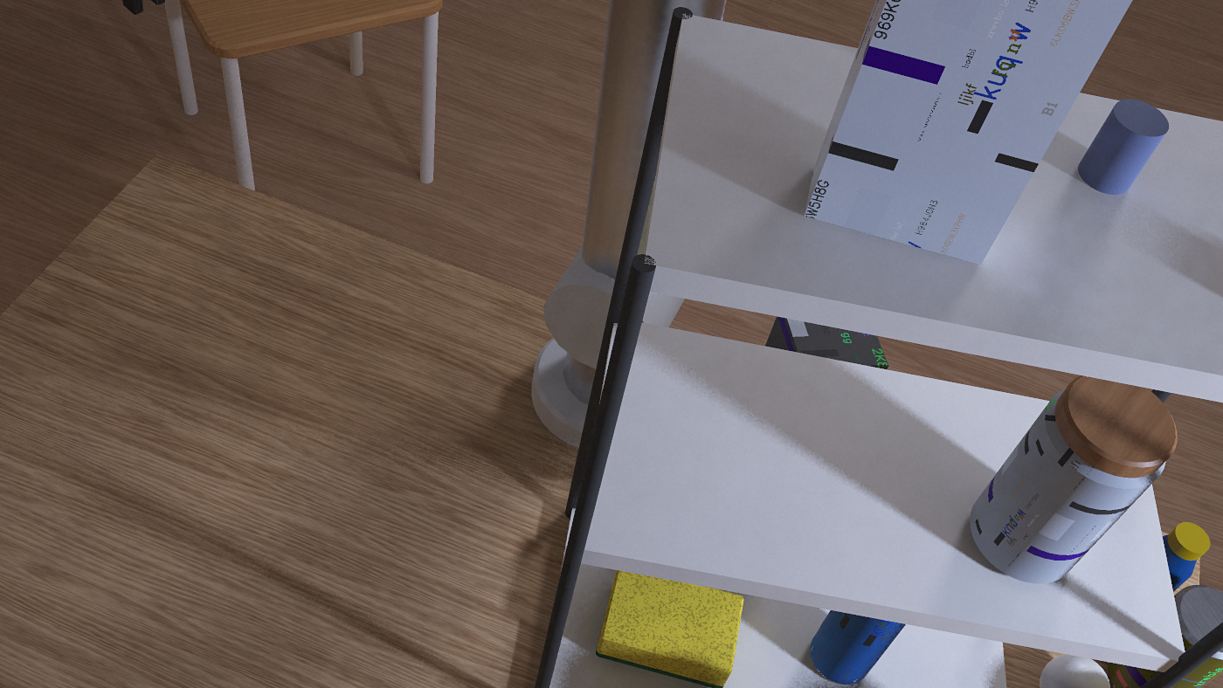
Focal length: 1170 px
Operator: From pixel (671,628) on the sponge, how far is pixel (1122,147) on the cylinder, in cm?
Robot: roughly 53.5 cm
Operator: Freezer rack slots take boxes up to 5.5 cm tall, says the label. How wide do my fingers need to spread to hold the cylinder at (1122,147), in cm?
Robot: Looks like 2.7 cm.
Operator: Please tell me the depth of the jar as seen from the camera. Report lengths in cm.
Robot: Somewhere near 66.6 cm.
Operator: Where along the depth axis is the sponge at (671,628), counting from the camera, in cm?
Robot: Around 94.5 cm.
